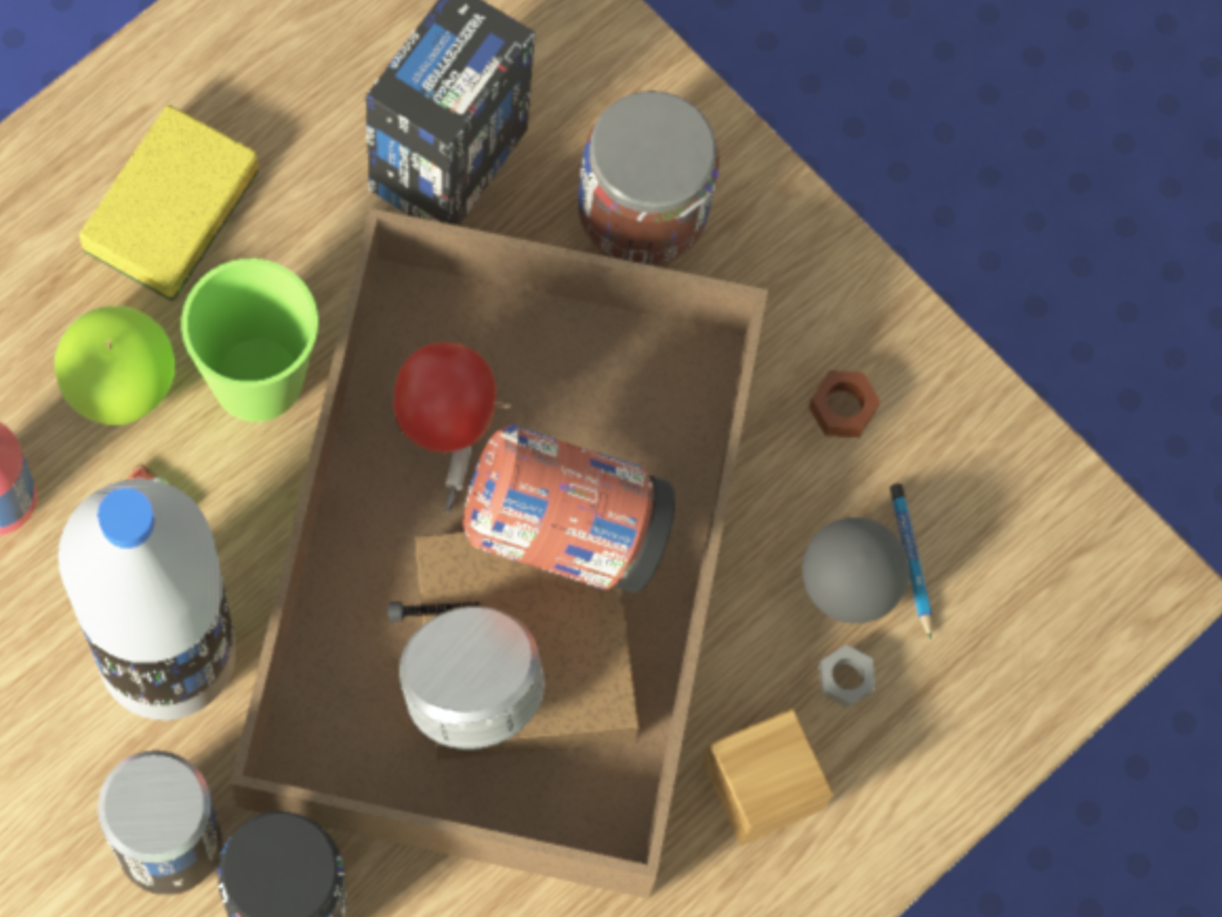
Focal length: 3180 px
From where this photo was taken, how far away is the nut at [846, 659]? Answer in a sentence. The distance between the lens and the nut at [846, 659] is 6.6 ft.
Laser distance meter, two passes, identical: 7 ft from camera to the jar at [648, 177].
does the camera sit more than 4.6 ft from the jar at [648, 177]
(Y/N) Y
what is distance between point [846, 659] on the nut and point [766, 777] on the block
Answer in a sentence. A string stretched from point [846, 659] on the nut to point [766, 777] on the block would measure 0.4 ft.
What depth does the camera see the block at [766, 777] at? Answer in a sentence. The distance from the camera to the block at [766, 777] is 6.7 ft.
